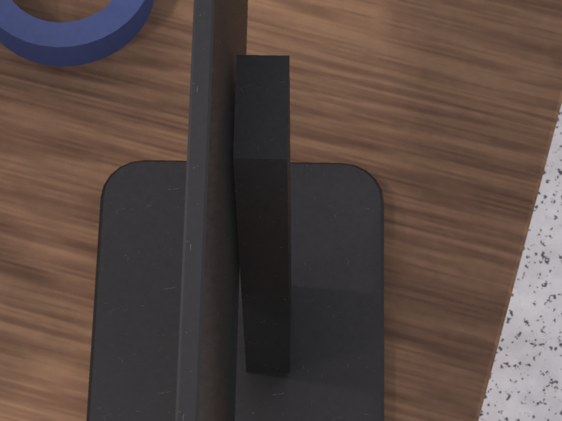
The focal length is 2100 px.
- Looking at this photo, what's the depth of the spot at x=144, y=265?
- 1.24 metres.
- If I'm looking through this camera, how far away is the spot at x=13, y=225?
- 1.263 metres.
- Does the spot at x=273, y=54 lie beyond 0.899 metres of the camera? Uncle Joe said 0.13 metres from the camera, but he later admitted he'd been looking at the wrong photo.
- Yes.
